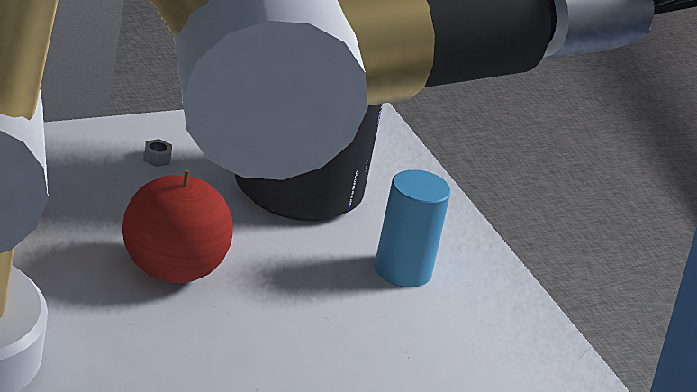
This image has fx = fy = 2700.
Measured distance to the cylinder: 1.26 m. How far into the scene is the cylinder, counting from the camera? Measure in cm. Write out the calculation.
Depth: about 126.0 cm (given)
No estimate is needed, so the answer is 126.0 cm.
